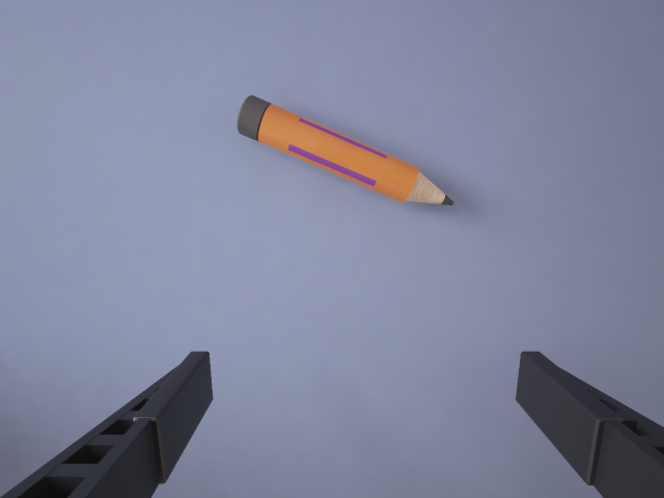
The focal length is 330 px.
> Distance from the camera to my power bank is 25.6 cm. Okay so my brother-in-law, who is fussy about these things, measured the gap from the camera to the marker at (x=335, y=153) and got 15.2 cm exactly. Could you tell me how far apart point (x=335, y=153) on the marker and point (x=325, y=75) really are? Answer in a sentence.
I get 4.4 cm.
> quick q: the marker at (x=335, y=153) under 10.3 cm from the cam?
No
